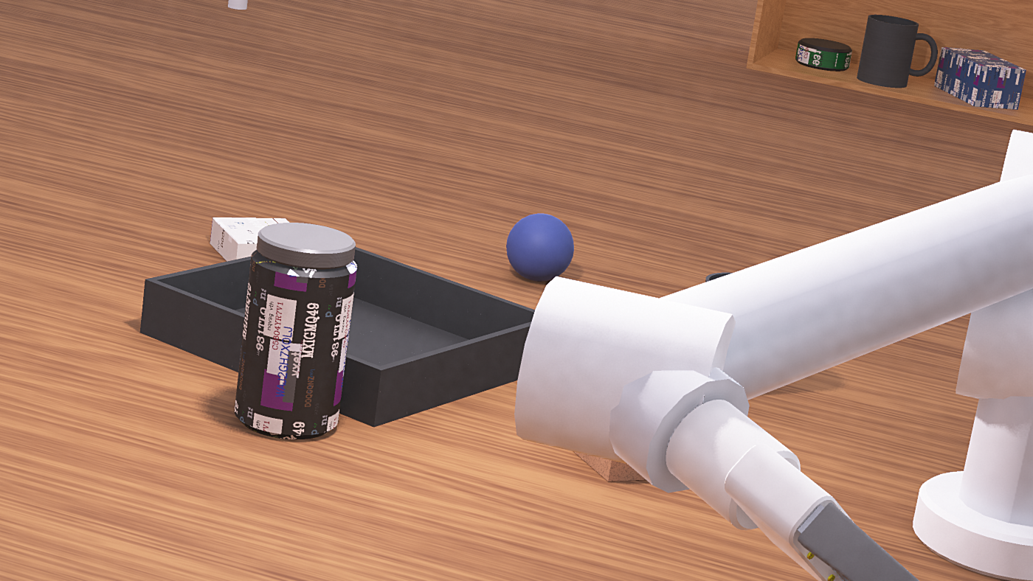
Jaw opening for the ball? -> 0.07 metres
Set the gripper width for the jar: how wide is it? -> 0.08 metres
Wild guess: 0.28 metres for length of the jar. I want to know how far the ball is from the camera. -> 2.19 metres
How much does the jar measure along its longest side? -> 0.16 metres
